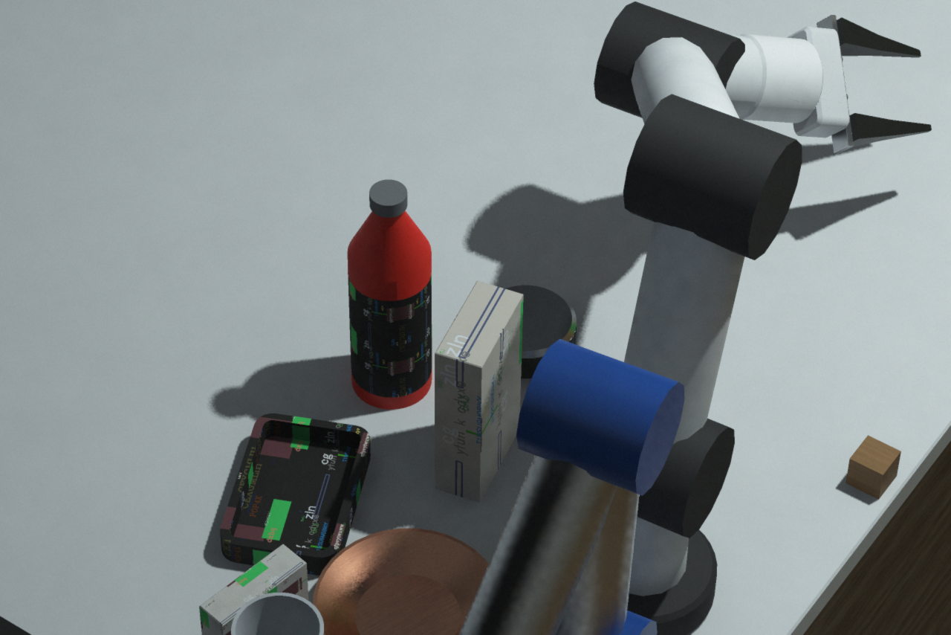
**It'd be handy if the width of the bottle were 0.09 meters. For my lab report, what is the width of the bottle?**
0.07 meters

